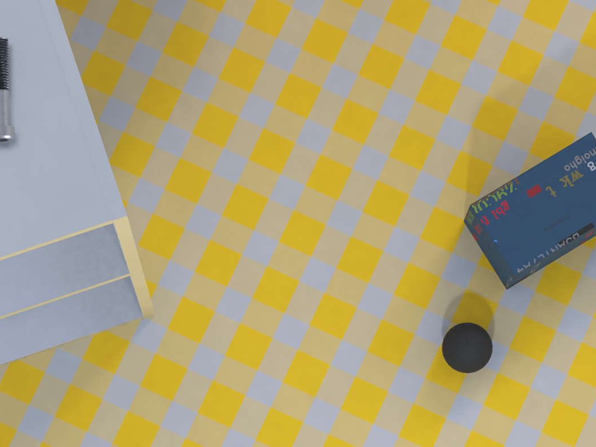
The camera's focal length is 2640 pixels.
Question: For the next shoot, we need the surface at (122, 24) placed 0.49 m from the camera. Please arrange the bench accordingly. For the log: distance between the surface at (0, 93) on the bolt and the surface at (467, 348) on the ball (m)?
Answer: 0.56

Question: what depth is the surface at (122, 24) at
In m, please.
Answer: 2.3

